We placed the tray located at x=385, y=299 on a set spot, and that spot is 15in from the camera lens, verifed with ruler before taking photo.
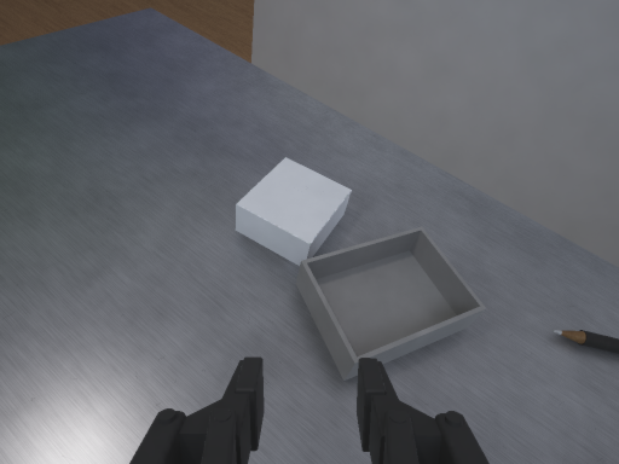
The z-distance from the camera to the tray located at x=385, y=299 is 15in.
